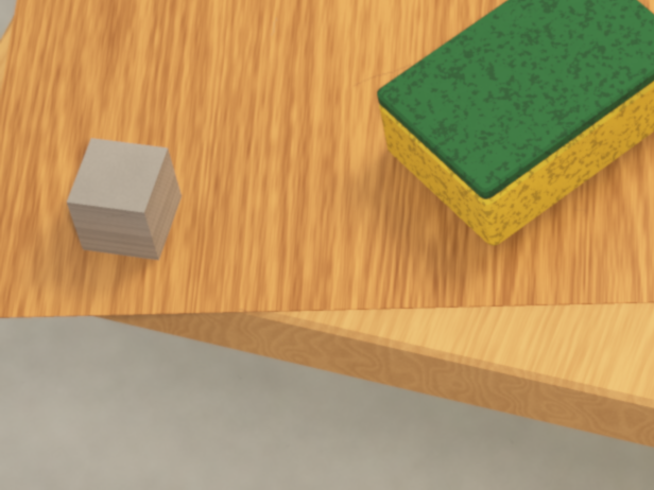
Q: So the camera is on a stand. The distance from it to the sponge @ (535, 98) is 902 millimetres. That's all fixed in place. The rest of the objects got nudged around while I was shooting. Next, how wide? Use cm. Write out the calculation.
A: Distance from the camera = 90.2 cm (given)
Endpoints: (481, 18), (594, 173)
Span in pixels = sqrt((594 - 481)^2 + (173 - 18)^2) = 192 px
Focal length ≈ 2980 px
True span = distance from the camera * span in pixels / focal length = 90.2 * 192 / 2980 = 5.8 cm
